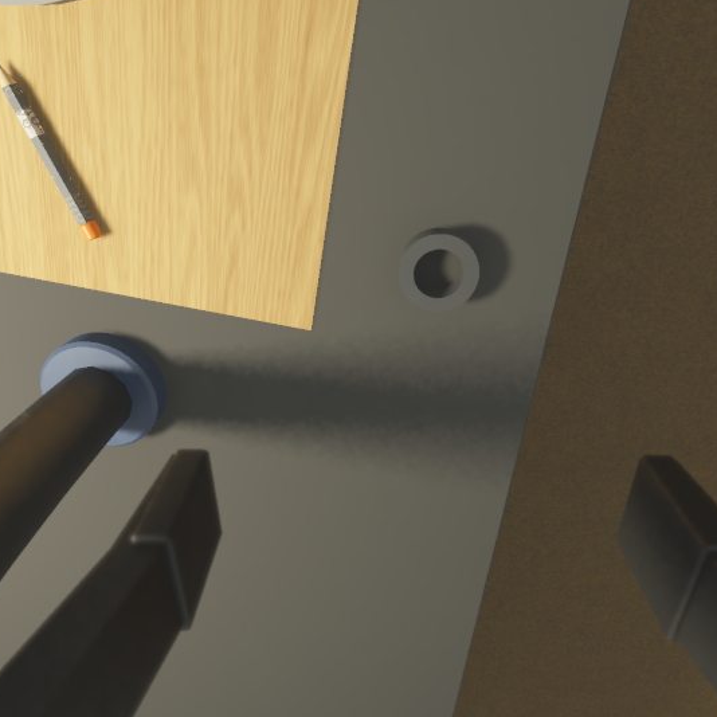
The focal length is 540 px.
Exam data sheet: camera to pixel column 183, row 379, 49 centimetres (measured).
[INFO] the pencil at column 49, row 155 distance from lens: 40 centimetres
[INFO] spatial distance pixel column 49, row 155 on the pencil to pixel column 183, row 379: 20 centimetres
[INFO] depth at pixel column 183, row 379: 49 centimetres
